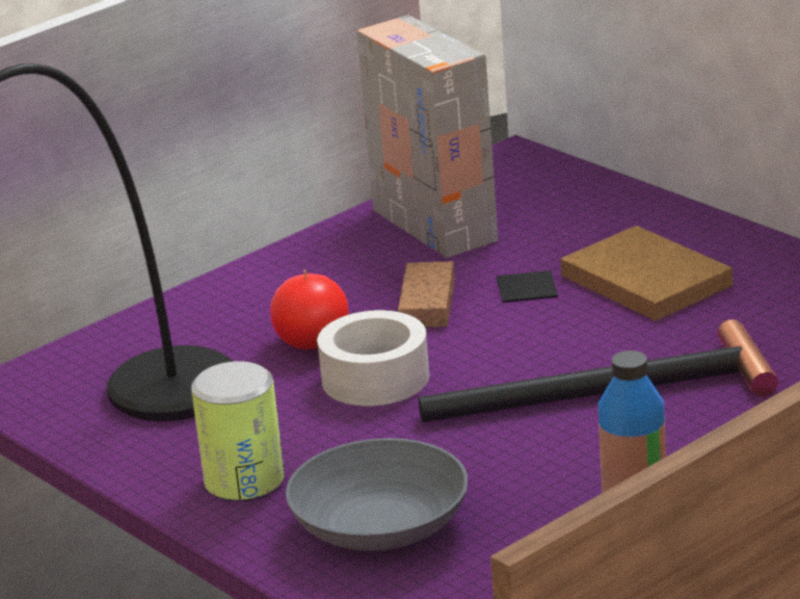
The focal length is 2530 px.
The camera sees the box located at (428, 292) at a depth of 259cm.
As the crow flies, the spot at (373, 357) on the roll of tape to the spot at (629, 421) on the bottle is 34cm.
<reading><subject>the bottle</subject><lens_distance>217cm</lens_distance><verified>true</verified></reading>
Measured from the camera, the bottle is 217cm away.
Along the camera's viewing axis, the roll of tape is 243cm out.
